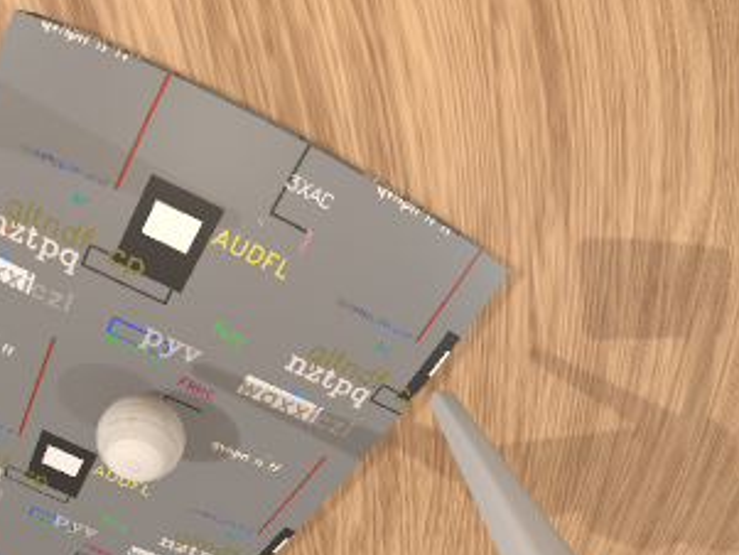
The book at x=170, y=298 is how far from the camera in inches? 5.7 inches
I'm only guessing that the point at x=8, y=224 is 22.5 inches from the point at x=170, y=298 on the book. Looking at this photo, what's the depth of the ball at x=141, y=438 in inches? 5.3 inches
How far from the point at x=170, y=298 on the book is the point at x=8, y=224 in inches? 2.1 inches
